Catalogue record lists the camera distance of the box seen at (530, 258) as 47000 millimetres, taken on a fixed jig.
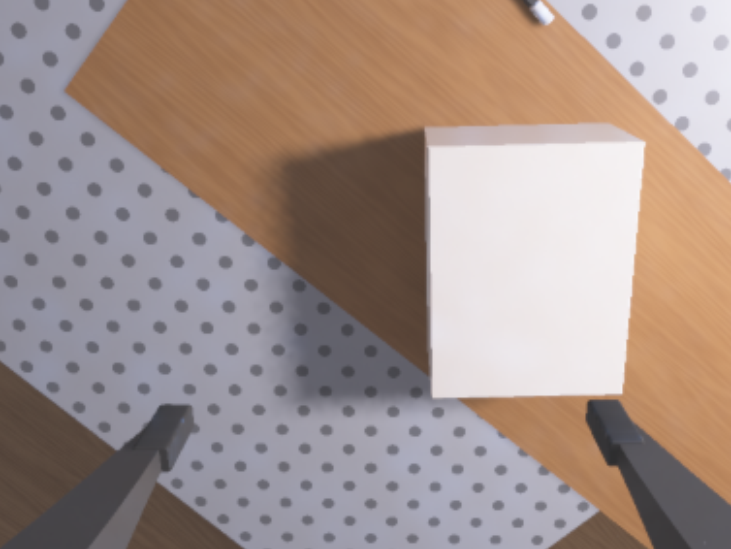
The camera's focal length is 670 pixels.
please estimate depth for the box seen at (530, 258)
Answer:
About 377 millimetres, going by the photo. Is 47000 millimetres a typo?
